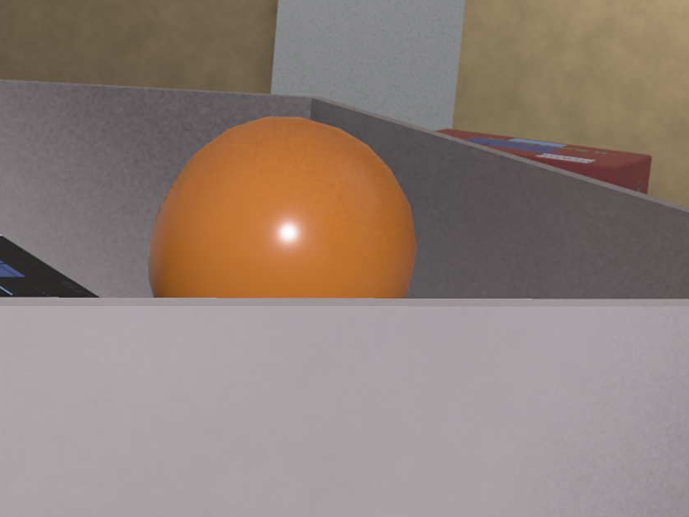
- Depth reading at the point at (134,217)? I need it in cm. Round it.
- 65 cm
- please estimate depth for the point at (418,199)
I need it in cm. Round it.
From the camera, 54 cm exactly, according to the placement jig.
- 54 cm
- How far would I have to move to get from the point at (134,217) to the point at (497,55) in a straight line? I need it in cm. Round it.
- 260 cm
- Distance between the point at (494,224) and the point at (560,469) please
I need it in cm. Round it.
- 22 cm
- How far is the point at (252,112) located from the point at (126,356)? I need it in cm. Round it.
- 38 cm
